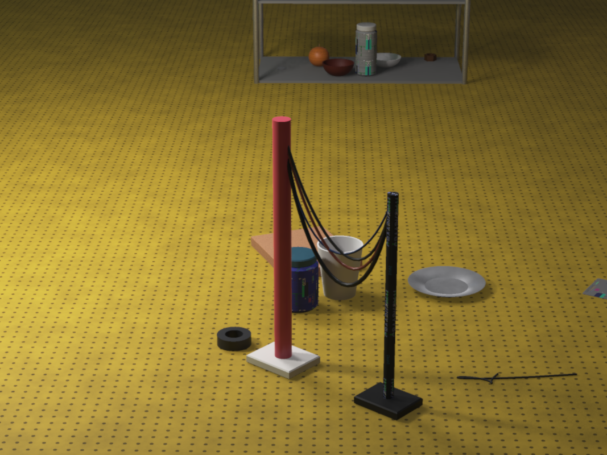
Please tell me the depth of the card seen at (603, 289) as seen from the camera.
2.72 m.
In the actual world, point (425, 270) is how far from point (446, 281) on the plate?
0.05 m.
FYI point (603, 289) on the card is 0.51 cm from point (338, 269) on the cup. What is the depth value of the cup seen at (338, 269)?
2.64 m.
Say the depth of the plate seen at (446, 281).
2.74 m.
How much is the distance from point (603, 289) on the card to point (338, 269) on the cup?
That 0.51 cm doesn't fit this picture. I'd estimate 0.51 m.
